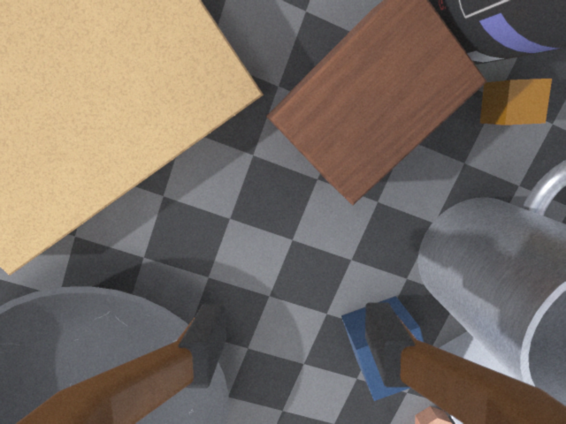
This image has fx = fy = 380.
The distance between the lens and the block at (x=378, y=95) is 14.3 centimetres.
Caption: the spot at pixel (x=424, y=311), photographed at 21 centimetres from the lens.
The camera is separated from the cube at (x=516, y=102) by 16.4 centimetres.
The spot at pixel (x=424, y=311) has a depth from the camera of 21 centimetres.
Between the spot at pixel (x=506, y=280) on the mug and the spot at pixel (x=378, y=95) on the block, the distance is 8.2 centimetres.
